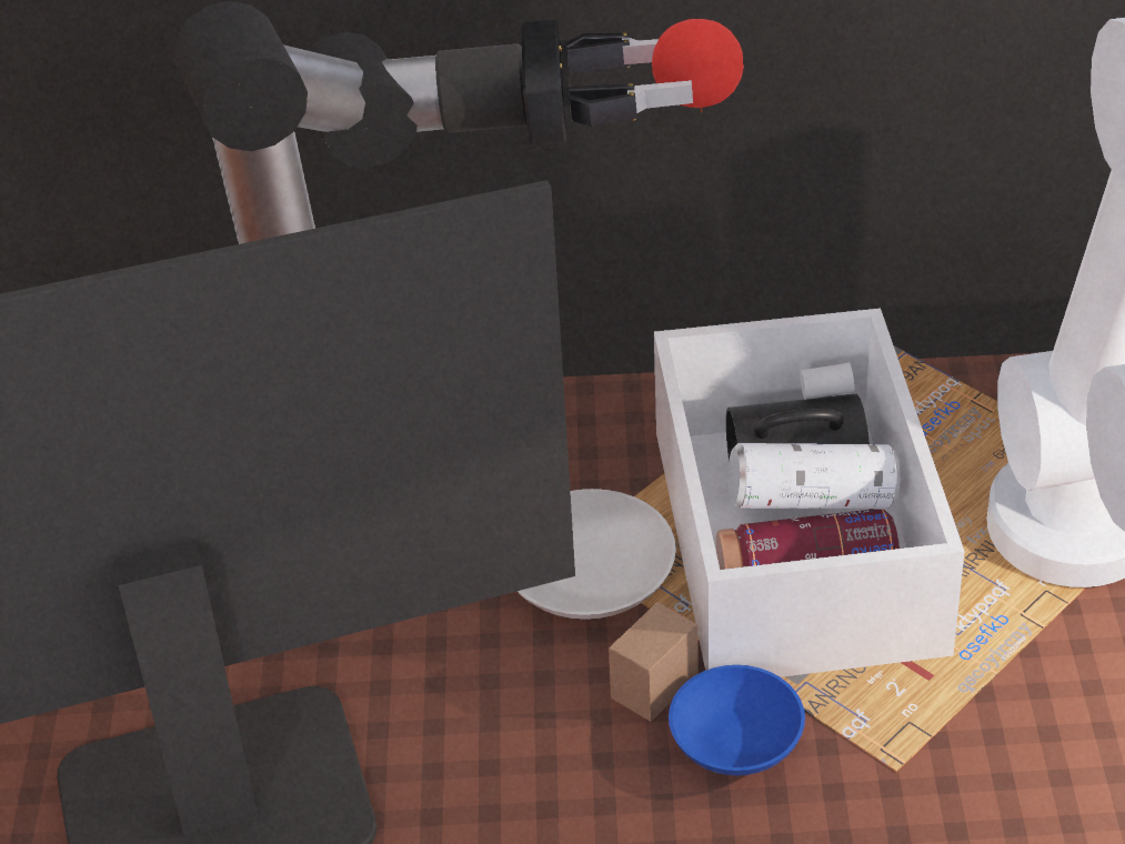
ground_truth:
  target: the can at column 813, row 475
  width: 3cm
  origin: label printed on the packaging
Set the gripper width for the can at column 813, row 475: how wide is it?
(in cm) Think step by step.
Real span = 3.0 cm (from the question)
No estimate is needed, so the answer is 3.0 cm.
